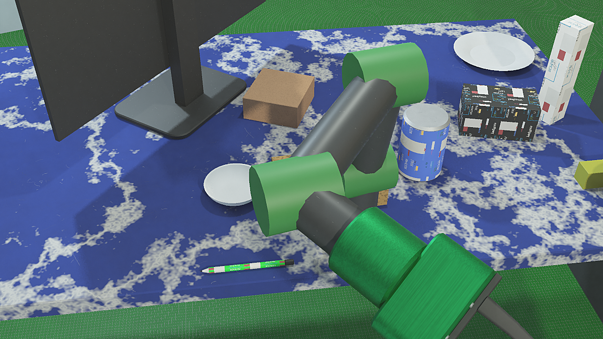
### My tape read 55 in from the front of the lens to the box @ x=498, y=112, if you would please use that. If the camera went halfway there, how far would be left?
27.5 in

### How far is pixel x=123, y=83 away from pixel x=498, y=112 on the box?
31.3 in

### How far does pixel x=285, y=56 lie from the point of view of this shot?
67.4 in

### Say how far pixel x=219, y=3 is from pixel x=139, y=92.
11.2 in

